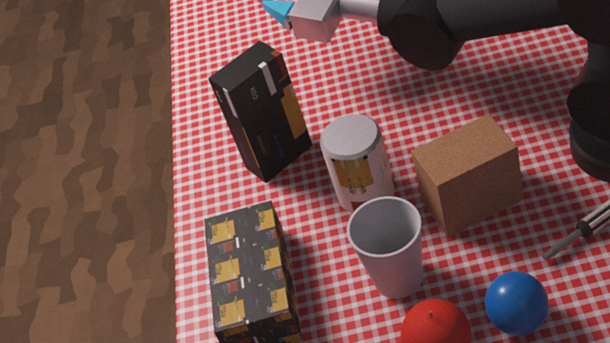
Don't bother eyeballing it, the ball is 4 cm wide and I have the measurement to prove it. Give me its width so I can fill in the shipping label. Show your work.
Real span = 4.0 cm (from the question)
Answer: 4.0 cm
